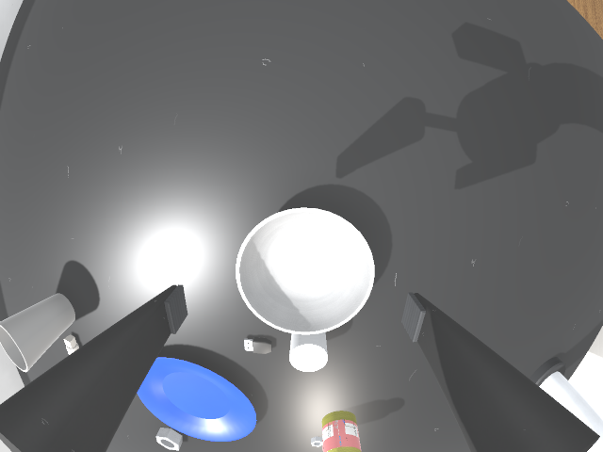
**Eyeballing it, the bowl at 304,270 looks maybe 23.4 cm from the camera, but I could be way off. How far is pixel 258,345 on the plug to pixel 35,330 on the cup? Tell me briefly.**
About 26.9 cm.

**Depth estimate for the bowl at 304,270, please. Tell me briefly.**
Close to 23.9 cm.

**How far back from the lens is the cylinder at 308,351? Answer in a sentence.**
The camera is 22 cm from the cylinder at 308,351.

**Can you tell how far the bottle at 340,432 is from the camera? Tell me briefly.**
Around 25.4 cm.

